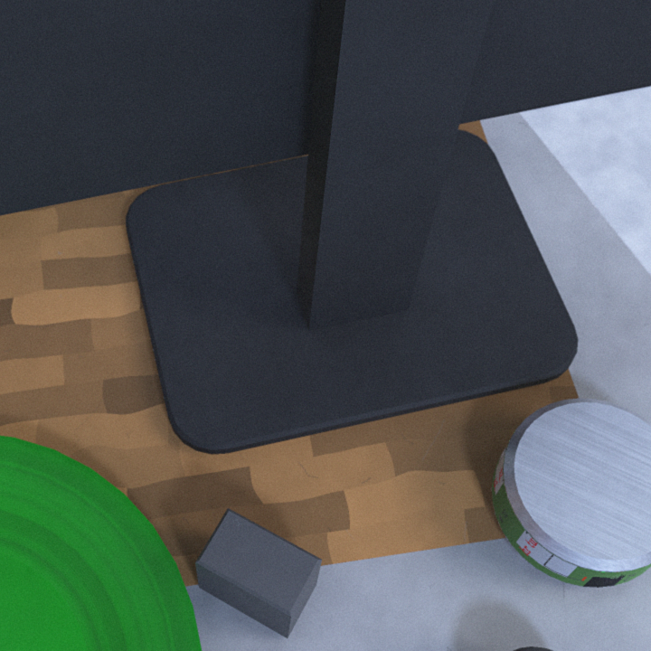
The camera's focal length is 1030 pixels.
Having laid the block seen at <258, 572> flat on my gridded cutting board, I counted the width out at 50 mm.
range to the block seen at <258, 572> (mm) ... 448
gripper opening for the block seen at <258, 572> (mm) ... 50
